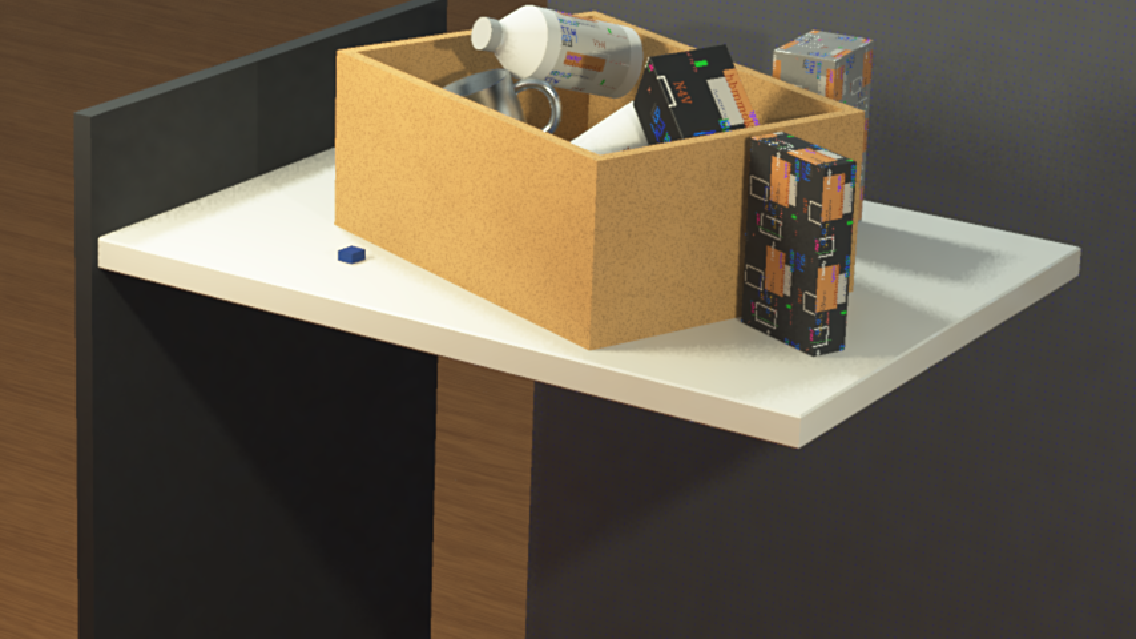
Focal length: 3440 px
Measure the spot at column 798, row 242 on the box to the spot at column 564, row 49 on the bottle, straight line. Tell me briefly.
roughly 0.36 metres
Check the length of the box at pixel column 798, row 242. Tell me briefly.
It comes to about 0.18 metres.
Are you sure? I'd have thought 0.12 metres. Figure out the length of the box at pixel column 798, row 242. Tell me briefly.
close to 0.18 metres
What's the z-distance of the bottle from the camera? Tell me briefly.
That's 3.18 metres.
